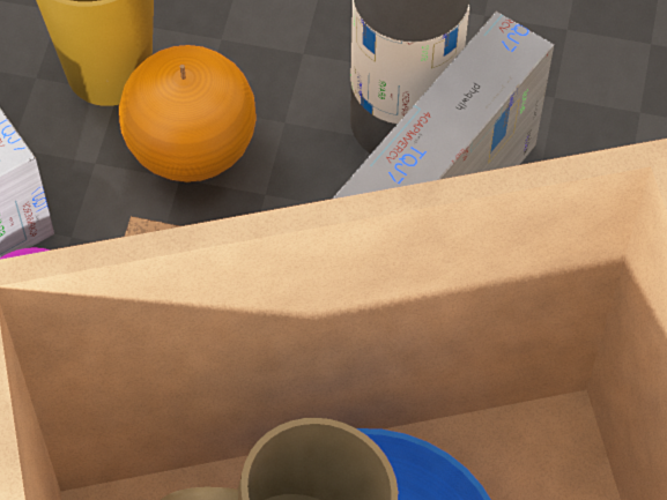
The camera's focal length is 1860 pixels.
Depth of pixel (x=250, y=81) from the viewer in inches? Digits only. 42
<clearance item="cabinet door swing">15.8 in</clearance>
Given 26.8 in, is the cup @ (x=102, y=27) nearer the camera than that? No
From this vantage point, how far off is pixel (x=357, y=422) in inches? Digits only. 37.1
